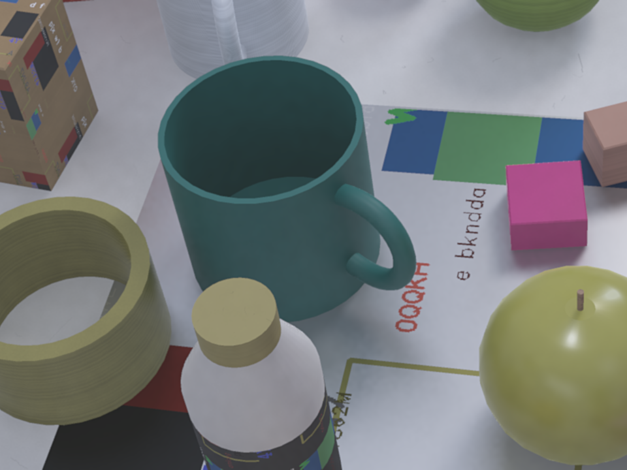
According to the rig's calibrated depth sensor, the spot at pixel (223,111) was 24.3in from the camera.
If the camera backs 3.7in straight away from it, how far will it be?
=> That would be 28in.
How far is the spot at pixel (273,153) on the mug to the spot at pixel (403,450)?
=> 6.1in
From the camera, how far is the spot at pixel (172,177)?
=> That's 22.3in.
